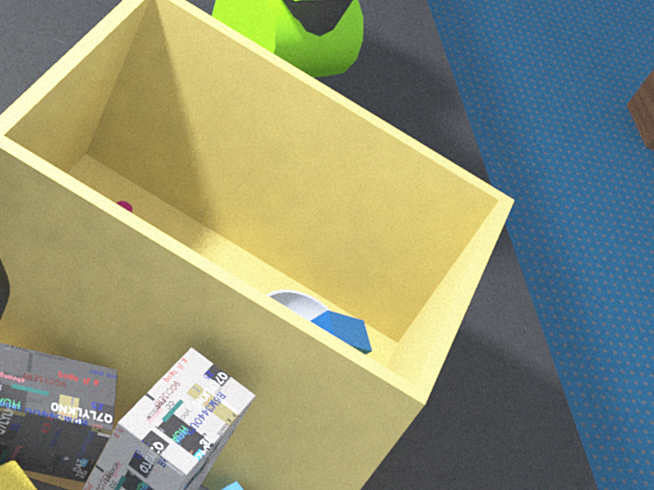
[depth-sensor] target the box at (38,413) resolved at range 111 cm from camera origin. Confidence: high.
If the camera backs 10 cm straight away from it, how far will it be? 121 cm
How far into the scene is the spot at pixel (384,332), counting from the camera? approx. 144 cm
